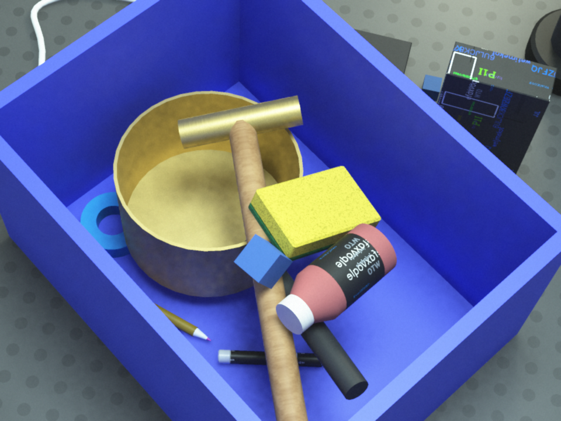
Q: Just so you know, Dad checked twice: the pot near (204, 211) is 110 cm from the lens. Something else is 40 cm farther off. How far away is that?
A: That comes to 150 cm.
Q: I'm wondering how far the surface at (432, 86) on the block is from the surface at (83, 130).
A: 37.2 cm
